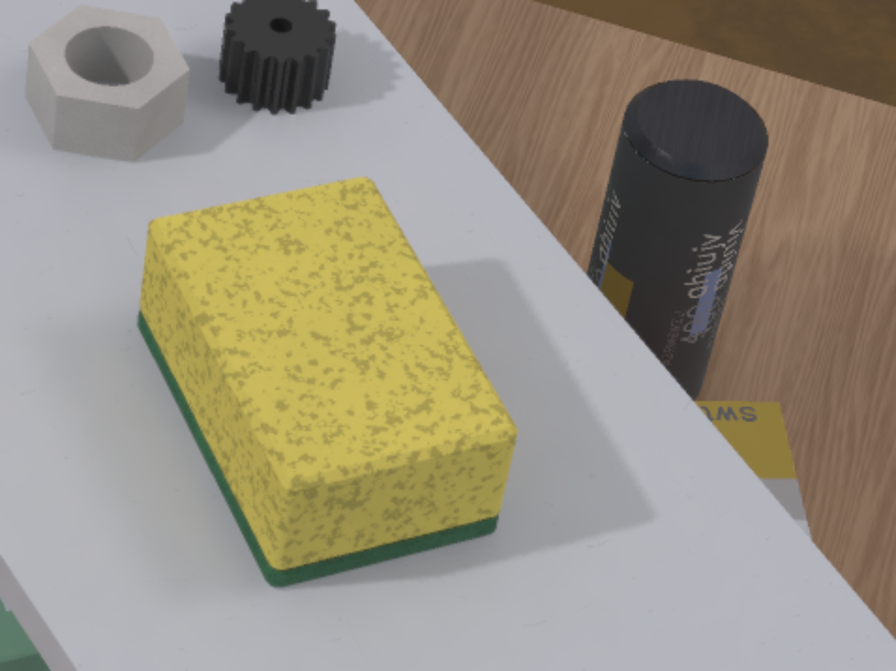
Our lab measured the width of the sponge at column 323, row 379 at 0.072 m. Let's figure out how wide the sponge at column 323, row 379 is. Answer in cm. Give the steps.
Actual span = 7.2 cm, as given
So the width is 7.2 cm.
